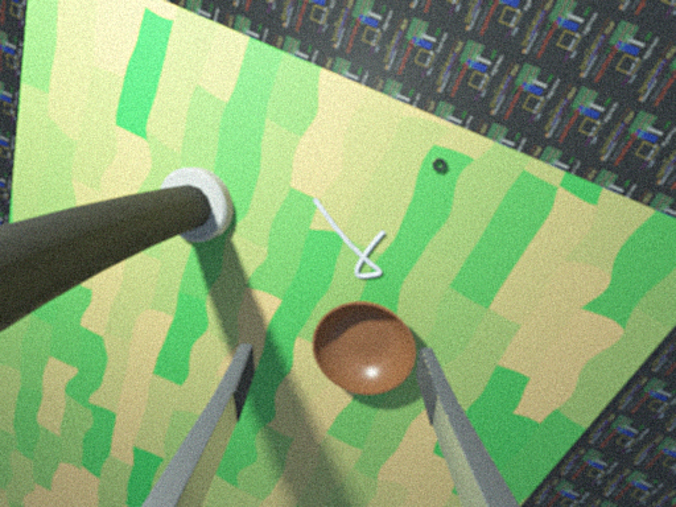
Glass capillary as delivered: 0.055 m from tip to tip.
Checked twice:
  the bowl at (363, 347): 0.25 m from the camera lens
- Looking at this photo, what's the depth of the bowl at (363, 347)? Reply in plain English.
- It's 0.25 m away.
